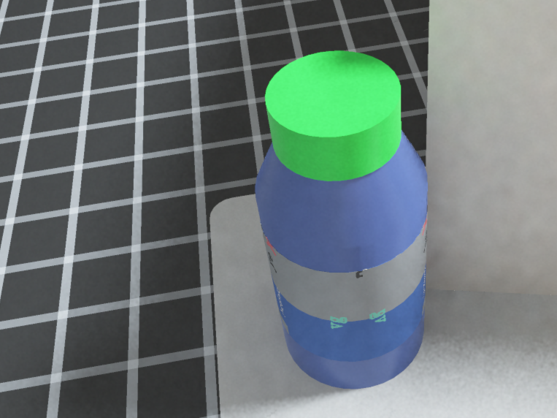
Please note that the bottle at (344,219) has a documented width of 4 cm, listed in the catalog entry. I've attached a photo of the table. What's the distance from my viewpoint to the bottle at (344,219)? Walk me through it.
Actual size ≈ 4.0 cm, as given
Opposite edges: (260, 219), (426, 219)
Size in the image = 426 - 260 = 166 px
Focal length ≈ 760 px
Distance from the camera = focal length * actual size / size in the image = 760 * 4.0 / 166 = 18.3 cm
